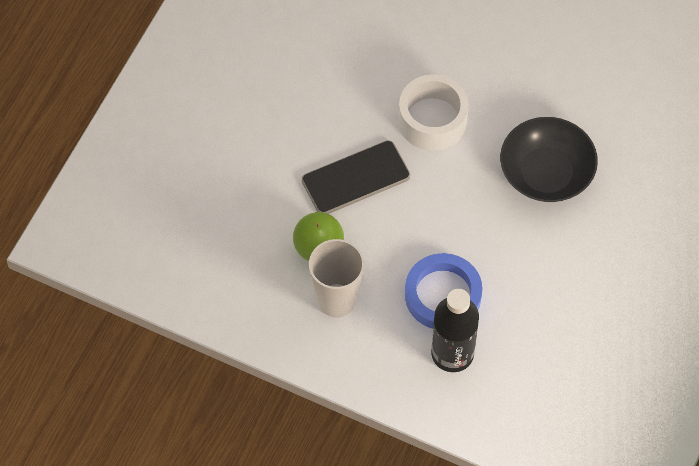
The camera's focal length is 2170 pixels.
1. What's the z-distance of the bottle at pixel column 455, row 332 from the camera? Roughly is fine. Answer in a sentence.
Its depth is about 2.8 m.
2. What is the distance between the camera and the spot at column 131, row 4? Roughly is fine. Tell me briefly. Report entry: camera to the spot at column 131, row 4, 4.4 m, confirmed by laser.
Depth: 4.4 m.
